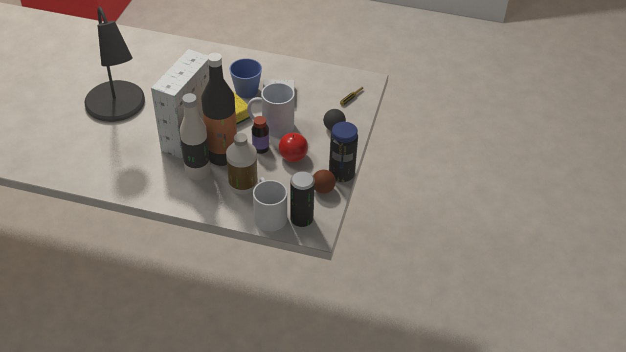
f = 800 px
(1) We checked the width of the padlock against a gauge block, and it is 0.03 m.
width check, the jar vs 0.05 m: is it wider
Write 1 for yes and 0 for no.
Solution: 1
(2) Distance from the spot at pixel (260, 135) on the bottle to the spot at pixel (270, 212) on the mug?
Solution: around 0.25 m
